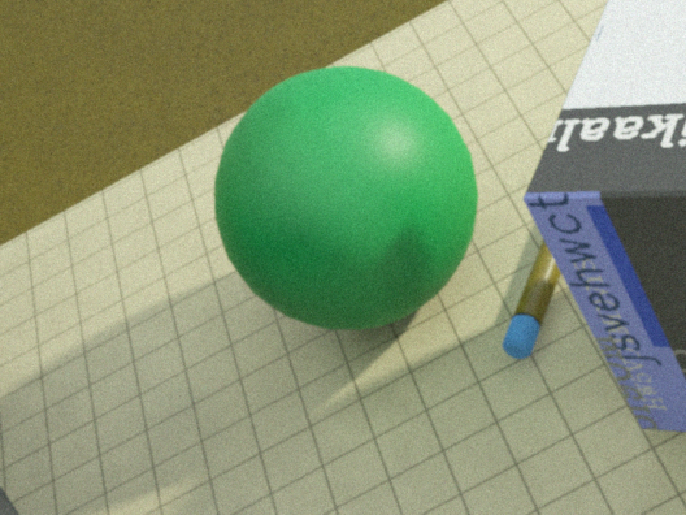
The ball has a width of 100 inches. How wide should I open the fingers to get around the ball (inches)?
It looks closer to 2.6 inches, so I'd double-check that 100 inches.
